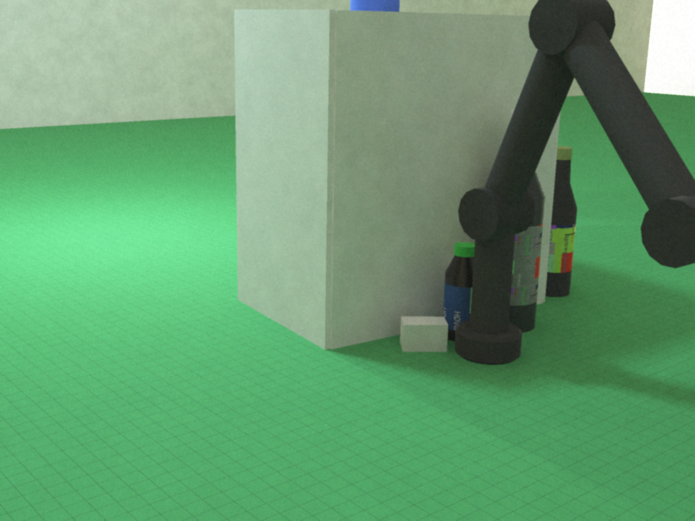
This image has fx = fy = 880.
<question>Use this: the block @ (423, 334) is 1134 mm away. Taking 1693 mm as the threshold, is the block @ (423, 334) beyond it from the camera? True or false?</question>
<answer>false</answer>
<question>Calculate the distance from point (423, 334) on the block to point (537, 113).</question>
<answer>~317 mm</answer>
